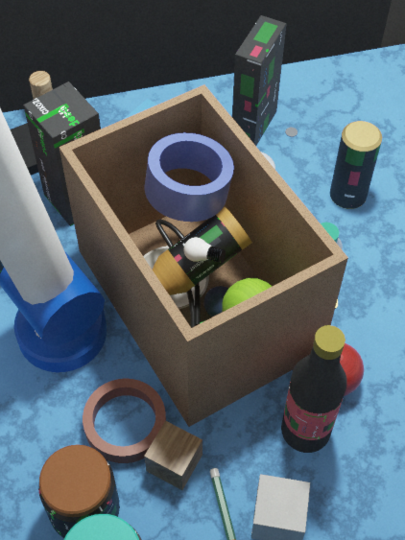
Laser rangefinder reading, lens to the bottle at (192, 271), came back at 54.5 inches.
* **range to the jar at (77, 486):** 48 inches
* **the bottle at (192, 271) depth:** 54.5 inches
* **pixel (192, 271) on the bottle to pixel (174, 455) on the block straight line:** 11.1 inches
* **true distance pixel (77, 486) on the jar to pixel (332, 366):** 15.3 inches
